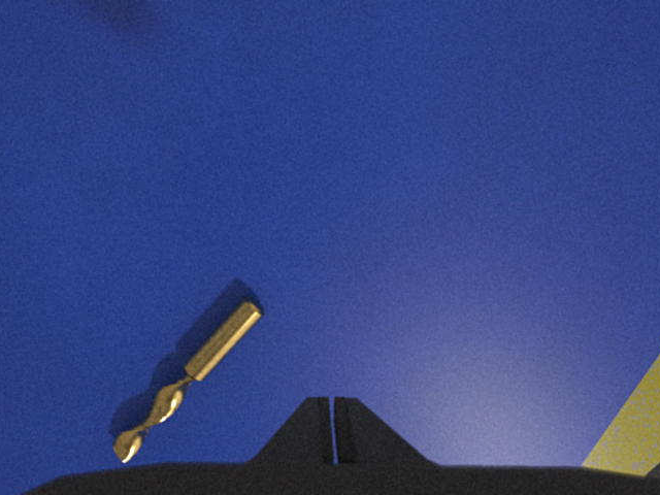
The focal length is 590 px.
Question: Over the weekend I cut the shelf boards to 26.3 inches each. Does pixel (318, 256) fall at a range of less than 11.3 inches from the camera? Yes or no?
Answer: Yes.

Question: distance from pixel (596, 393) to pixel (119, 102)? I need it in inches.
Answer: ~7.7 inches.

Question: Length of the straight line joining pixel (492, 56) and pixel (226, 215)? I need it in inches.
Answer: ~3.9 inches.

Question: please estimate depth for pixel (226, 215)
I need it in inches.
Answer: ~7.6 inches.

